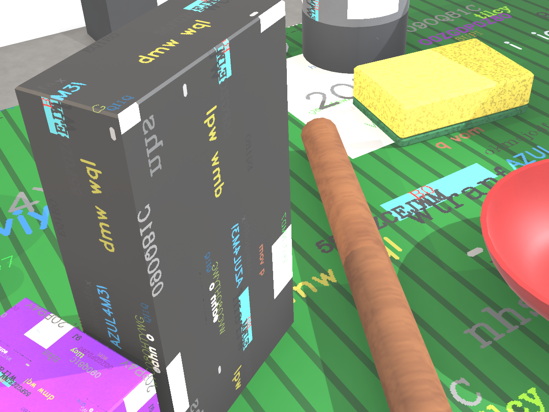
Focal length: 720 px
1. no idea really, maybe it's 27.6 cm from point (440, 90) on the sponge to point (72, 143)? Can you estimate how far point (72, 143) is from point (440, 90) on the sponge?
33 cm
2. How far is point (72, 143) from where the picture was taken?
21.7 cm
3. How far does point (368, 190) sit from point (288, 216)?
14.3 cm
